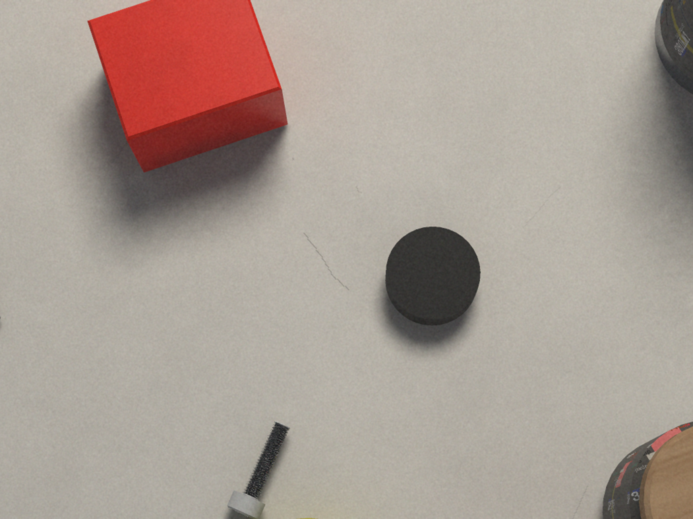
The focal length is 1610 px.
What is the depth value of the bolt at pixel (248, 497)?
about 69.5 centimeters
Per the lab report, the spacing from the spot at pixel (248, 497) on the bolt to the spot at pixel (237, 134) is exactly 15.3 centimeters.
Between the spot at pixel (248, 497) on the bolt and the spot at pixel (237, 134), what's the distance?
15.3 centimeters
